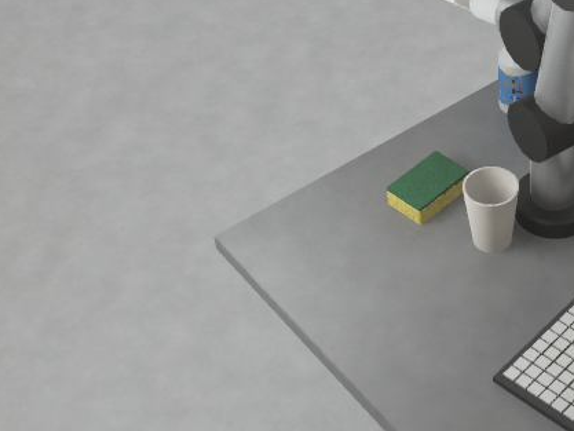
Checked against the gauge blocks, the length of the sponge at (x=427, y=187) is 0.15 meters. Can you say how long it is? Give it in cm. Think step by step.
Physical size = 15.0 cm (from the question)
So the length is 15.0 cm.
